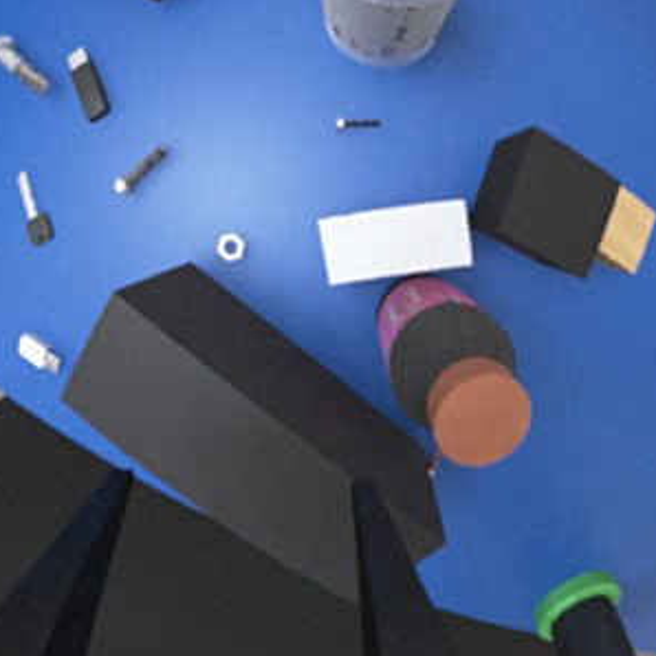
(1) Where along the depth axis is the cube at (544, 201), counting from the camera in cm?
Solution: 15.6 centimetres
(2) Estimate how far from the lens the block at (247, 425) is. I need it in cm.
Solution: 15.3 centimetres
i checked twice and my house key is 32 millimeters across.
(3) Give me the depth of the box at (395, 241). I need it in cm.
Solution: 16.3 centimetres
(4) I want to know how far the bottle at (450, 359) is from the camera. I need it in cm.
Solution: 12.4 centimetres
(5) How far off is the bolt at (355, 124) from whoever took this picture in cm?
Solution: 19.3 centimetres
